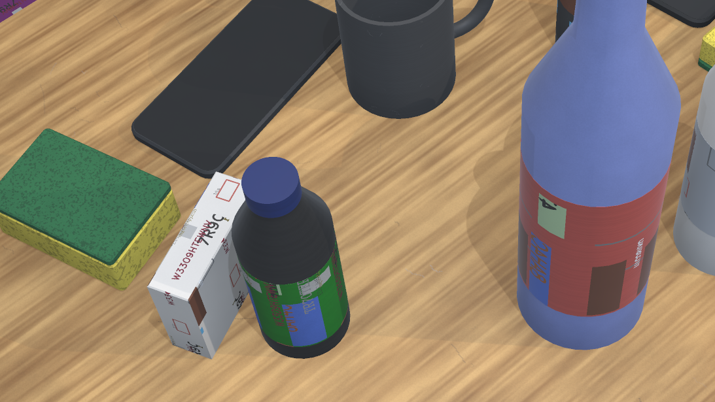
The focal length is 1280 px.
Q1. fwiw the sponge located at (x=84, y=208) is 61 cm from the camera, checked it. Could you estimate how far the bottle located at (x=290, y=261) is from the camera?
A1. 52 cm

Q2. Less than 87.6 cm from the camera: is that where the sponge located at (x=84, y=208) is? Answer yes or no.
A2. yes

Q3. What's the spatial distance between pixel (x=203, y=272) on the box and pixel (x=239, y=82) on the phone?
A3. 15.5 cm

